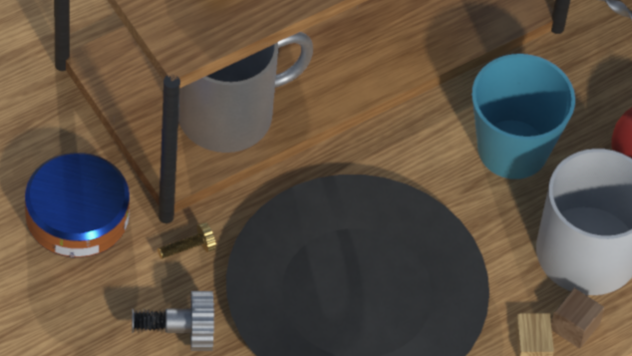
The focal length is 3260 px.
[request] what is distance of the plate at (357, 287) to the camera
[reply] 265cm.
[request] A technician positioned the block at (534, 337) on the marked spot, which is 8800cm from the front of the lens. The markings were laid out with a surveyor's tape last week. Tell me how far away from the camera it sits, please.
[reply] That 8800cm doesn't fit this picture. I'd estimate 262cm.
